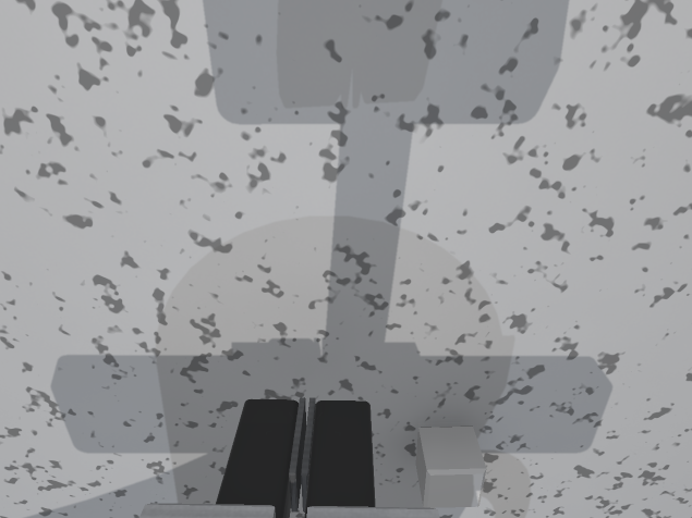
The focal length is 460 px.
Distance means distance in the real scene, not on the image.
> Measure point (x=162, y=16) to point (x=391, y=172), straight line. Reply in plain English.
I get 0.065 meters.
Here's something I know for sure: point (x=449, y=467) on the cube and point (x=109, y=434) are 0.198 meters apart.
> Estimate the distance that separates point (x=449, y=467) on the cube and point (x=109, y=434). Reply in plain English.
0.198 meters
